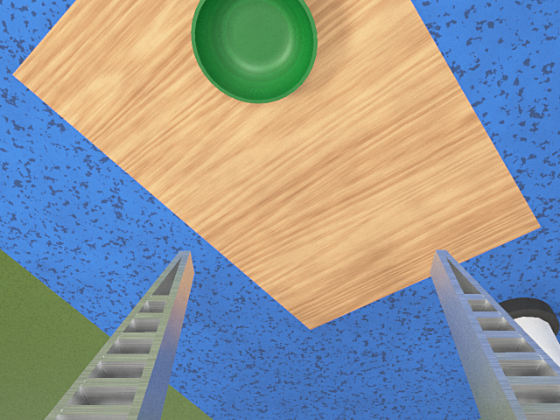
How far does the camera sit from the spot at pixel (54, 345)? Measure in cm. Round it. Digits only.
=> 197
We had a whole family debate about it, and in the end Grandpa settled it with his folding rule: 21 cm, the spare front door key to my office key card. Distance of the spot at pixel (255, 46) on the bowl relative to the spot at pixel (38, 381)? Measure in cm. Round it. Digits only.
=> 241
